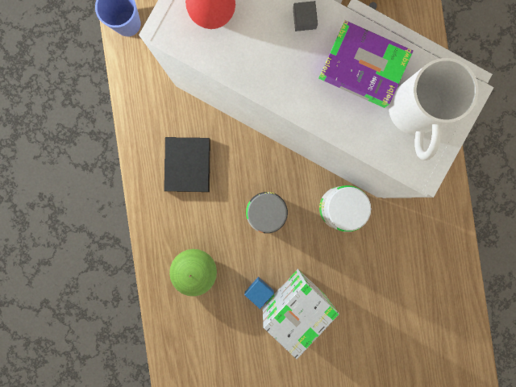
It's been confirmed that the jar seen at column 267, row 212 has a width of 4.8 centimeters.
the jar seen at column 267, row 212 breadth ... 4.8 centimeters
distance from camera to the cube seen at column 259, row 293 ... 72.5 centimeters
